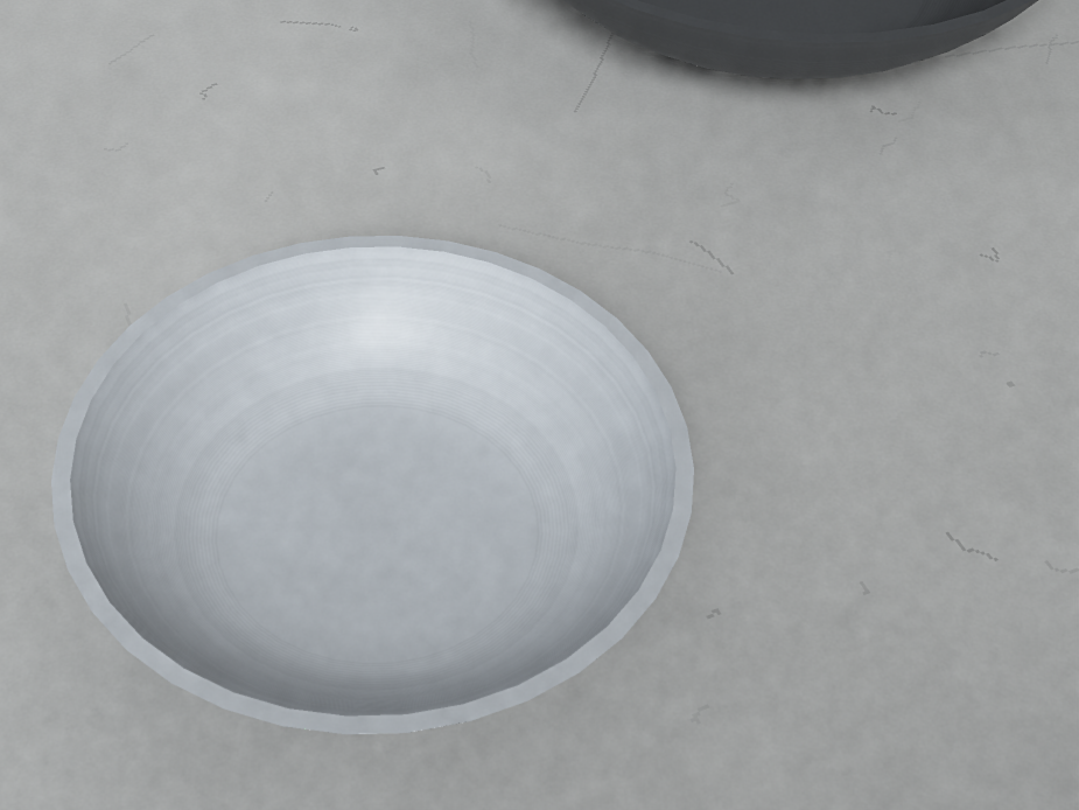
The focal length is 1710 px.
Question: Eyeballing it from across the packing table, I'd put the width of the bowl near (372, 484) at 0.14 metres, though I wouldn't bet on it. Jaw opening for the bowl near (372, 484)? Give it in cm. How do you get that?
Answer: Distance from the camera ≈ 27.8 cm
Opposite edges: (51, 484), (692, 484)
Size in pixels = 692 - 51 = 641 px
Actual size = distance from the camera * size in pixels / focal length = 27.8 * 641 / 1710 = 10.4 cm
